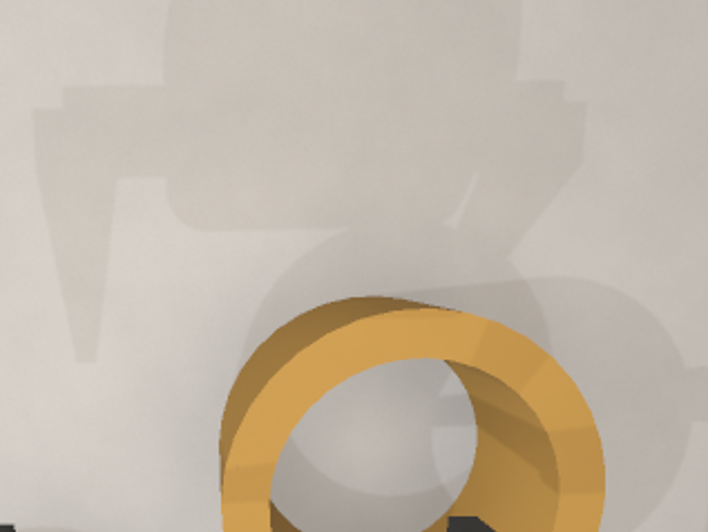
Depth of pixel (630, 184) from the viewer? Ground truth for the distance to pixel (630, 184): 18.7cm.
18.7cm.

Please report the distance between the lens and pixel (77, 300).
14.9cm.

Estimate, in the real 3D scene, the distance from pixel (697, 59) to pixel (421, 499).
14.5cm.

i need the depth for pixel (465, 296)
17.6cm.

